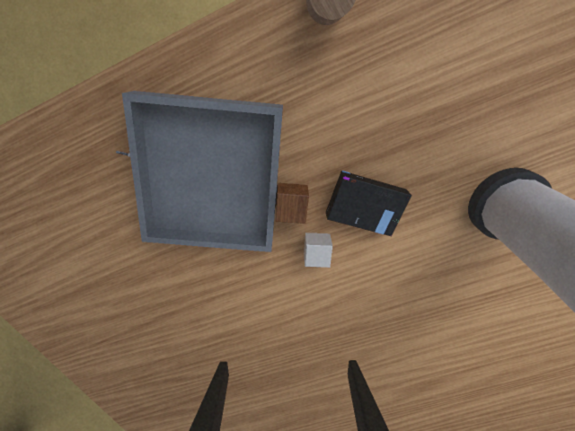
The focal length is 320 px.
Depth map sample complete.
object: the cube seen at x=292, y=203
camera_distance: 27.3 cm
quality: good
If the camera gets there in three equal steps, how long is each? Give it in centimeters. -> 9.1 cm
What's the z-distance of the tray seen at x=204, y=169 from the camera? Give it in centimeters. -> 28.6 cm
